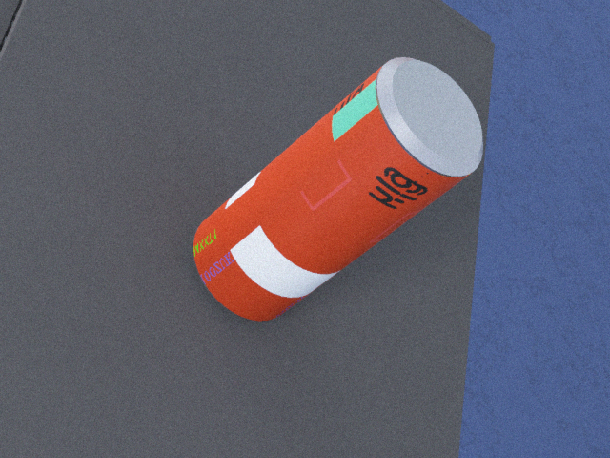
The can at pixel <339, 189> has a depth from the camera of 55 cm.
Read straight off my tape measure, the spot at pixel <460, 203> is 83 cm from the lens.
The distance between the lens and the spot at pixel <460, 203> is 83 cm.
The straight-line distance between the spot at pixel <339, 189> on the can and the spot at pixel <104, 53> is 17 cm.
